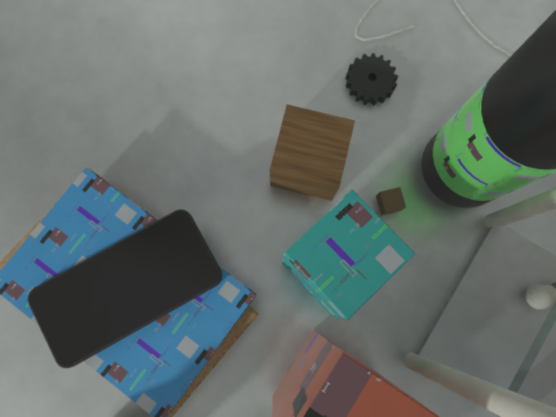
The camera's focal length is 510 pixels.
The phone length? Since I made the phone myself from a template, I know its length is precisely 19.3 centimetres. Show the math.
Real span ≈ 19.3 cm (your figure)
There's nothing to calculate: the length is 19.3 cm.
